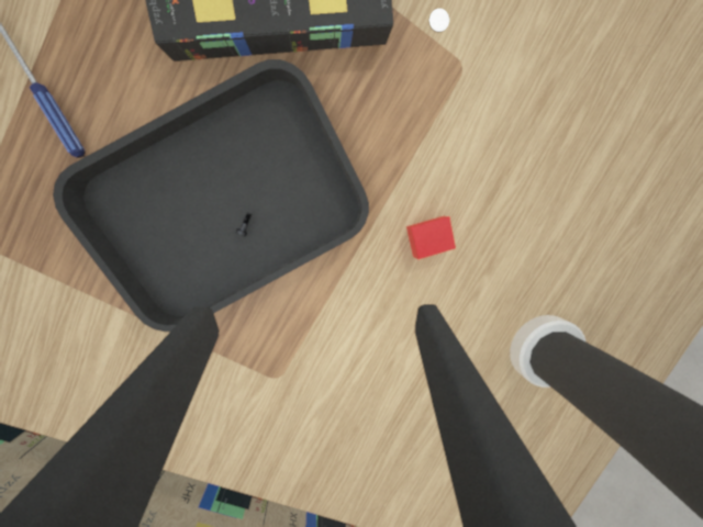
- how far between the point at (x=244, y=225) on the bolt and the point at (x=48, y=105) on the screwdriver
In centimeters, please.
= 19.8
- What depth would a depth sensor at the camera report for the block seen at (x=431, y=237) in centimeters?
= 31.4
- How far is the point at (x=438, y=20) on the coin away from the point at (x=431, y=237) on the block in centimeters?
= 21.9
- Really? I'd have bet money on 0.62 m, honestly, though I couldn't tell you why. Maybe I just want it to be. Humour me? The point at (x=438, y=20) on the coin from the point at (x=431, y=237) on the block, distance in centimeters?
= 21.9
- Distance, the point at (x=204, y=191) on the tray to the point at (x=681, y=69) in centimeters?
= 54.7
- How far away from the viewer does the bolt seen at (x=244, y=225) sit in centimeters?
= 29.9
